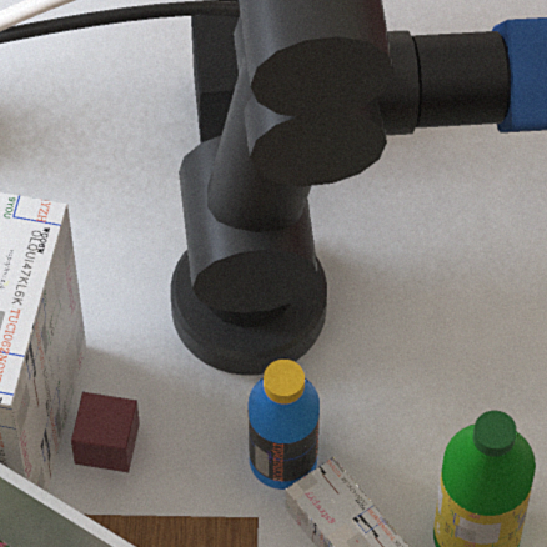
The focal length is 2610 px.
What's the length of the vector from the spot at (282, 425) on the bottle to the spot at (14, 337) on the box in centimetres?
22 centimetres.
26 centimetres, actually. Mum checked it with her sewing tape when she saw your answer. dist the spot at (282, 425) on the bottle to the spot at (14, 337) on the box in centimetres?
26 centimetres.
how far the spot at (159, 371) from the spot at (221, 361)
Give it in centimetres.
6 centimetres.
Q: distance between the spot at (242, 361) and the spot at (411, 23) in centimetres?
43 centimetres.
